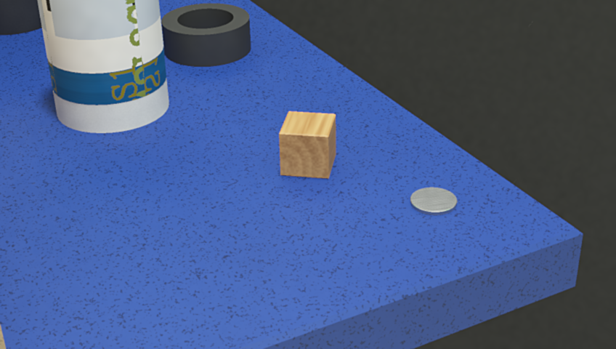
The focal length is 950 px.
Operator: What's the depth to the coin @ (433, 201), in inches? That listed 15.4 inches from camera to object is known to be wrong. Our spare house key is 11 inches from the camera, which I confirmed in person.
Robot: 15.7 inches
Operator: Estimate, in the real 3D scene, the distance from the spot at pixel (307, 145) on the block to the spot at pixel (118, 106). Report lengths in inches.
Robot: 4 inches
